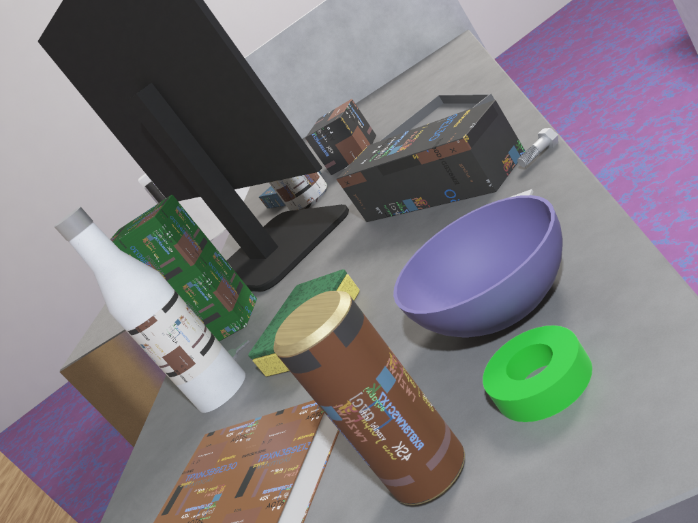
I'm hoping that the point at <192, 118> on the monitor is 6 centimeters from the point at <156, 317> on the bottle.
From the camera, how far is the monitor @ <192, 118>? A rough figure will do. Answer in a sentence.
The distance between the lens and the monitor @ <192, 118> is 91 centimeters.
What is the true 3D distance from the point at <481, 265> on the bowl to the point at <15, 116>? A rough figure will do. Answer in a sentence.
Measured in 3D, the distance from the point at <481, 265> on the bowl to the point at <15, 116> is 383 centimeters.
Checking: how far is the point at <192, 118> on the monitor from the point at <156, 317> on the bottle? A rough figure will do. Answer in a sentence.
As the crow flies, the point at <192, 118> on the monitor to the point at <156, 317> on the bottle is 32 centimeters.
